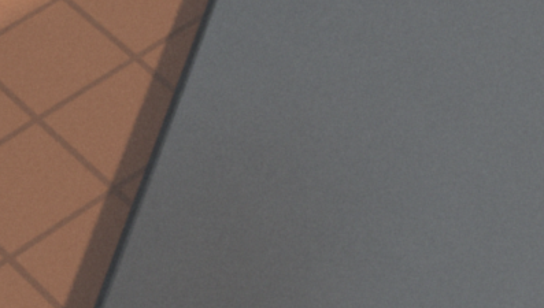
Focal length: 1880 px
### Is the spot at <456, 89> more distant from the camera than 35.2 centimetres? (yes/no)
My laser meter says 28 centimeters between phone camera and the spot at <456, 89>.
No

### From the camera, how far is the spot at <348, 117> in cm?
27.7 centimetres

